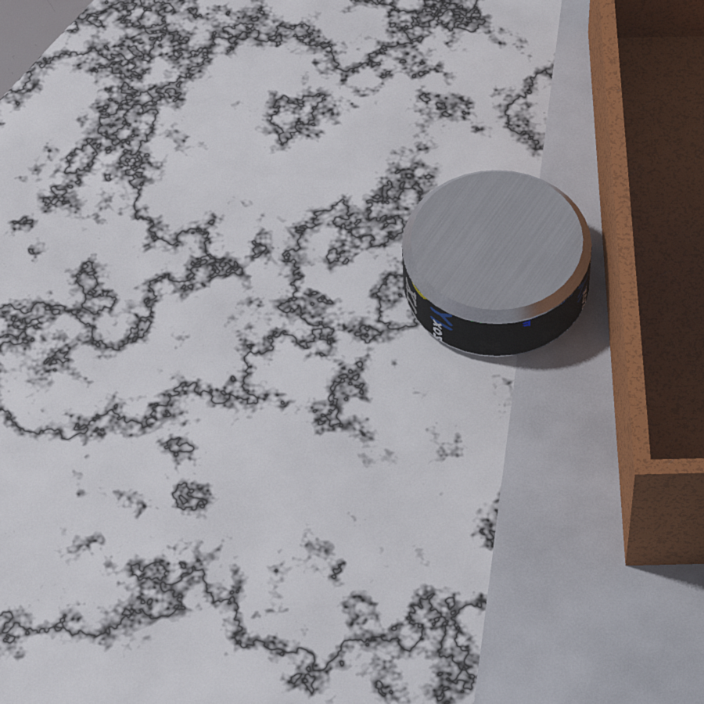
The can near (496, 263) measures 8.3 centimeters across.
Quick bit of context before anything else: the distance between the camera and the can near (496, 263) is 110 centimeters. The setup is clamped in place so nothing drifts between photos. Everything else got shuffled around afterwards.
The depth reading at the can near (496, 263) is 110 centimeters.
